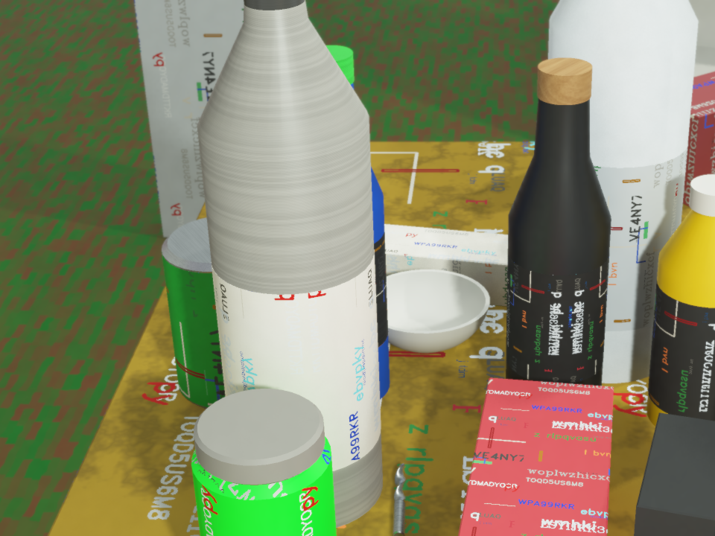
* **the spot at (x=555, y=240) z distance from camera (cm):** 74.3
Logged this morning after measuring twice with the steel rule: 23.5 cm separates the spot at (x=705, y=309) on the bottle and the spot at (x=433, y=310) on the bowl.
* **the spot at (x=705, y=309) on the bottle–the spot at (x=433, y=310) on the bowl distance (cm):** 23.5
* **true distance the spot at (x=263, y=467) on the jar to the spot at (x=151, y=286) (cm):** 184.1
